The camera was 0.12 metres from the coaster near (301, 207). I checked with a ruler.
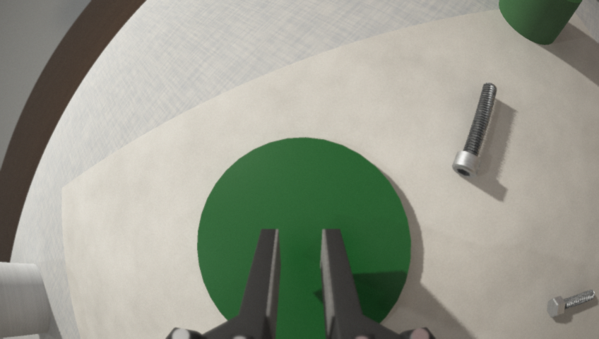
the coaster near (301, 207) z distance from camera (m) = 0.12
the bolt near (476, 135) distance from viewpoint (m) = 0.1
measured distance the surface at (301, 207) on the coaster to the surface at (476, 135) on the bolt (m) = 0.09
